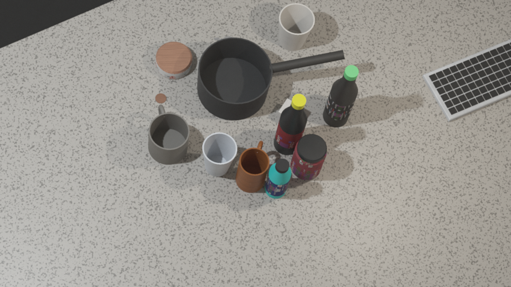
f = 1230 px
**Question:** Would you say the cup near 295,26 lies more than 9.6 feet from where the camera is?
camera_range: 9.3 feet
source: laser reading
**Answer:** No.

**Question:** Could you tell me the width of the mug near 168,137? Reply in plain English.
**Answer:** Measured across, the mug near 168,137 comes to 0.3 feet.

